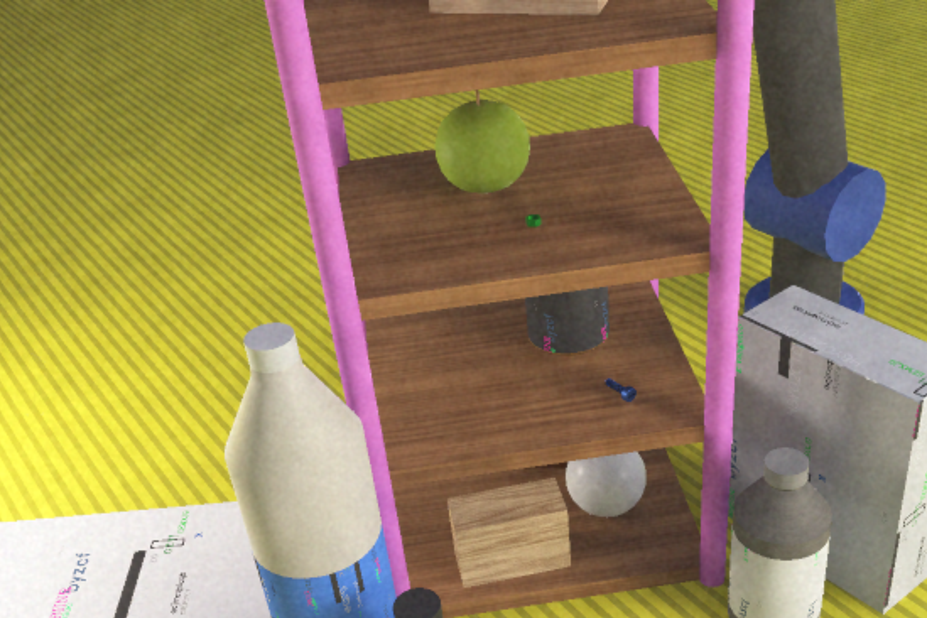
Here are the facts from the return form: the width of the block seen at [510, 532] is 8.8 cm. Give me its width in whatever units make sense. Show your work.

Actual size ≈ 8.8 cm, as given
There's nothing to calculate: the width is 8.8 cm.
